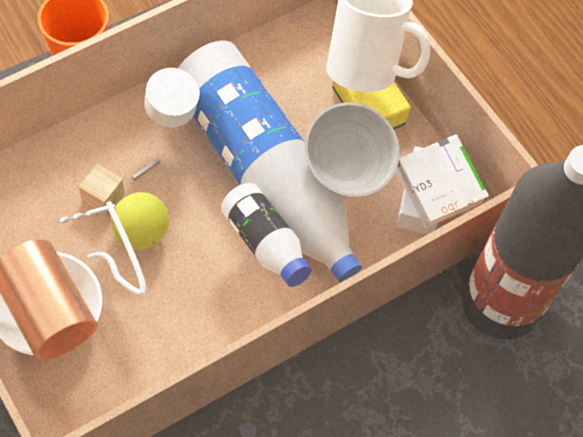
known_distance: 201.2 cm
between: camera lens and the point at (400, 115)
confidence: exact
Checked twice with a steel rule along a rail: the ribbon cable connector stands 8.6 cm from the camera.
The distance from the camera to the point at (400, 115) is 201.2 cm.
